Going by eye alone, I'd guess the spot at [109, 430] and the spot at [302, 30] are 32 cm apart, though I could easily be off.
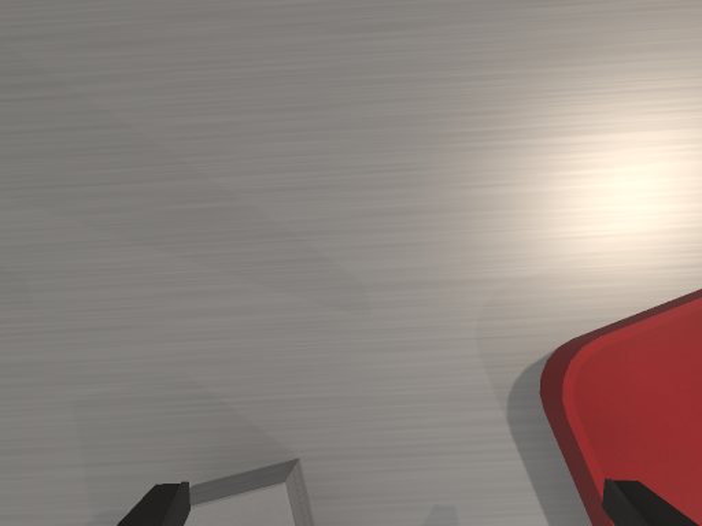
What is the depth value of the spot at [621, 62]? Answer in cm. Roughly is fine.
18
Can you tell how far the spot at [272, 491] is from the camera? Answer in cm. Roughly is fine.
13
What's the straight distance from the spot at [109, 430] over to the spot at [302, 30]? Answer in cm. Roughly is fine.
13
